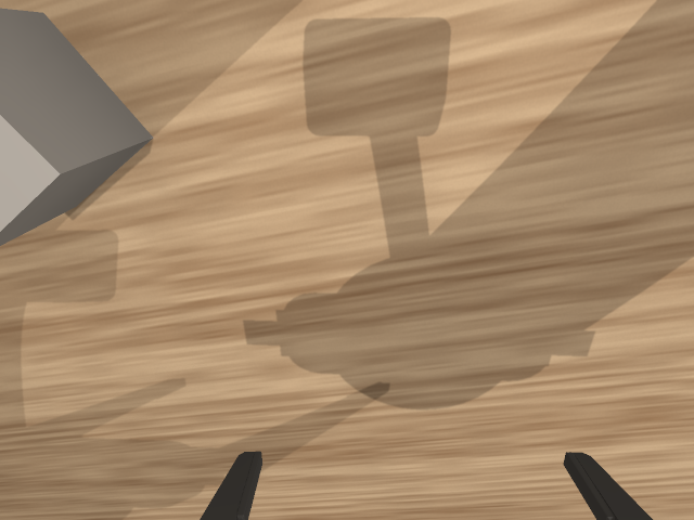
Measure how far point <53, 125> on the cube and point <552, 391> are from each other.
8.1 in
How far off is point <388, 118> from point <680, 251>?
4.5 in
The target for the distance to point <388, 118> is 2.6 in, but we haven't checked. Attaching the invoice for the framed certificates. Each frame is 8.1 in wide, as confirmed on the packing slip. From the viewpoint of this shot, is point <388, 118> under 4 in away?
no
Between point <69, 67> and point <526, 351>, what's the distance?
7.5 in
